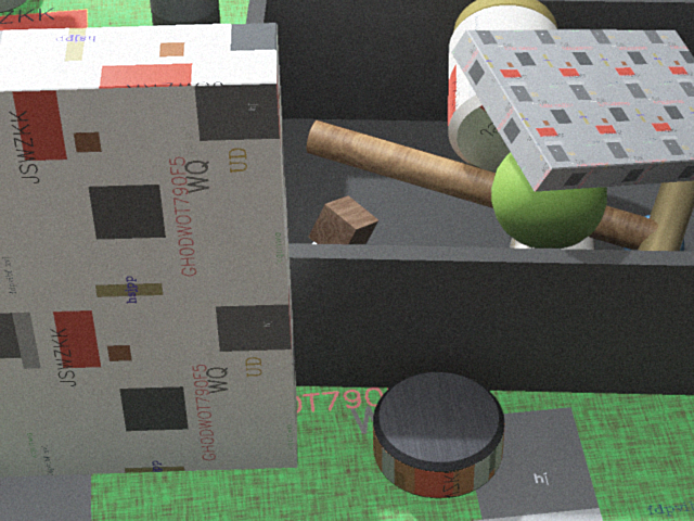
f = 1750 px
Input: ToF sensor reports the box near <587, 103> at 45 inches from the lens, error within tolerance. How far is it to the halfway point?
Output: 22.5 inches
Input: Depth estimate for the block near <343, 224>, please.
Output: 45.8 inches
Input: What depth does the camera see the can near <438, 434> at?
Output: 43.3 inches
